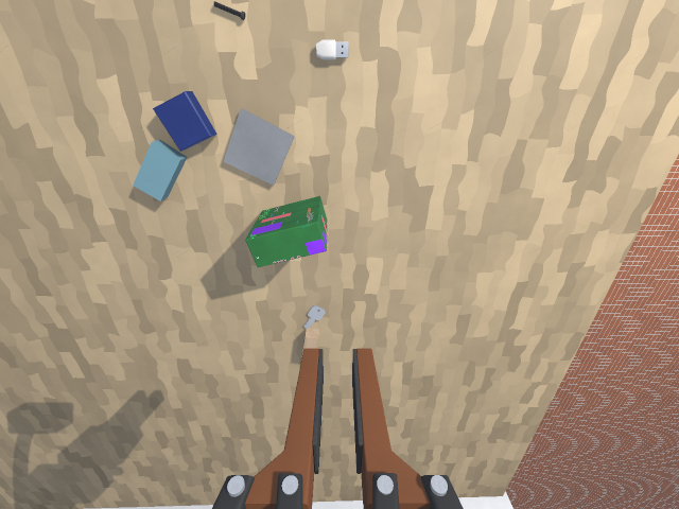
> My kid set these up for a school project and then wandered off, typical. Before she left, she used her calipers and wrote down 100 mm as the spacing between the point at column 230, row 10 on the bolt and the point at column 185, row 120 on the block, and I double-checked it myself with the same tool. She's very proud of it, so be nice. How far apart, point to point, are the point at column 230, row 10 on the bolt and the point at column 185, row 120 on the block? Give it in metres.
0.1 metres.
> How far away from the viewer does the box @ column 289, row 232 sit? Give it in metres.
Around 0.268 metres.
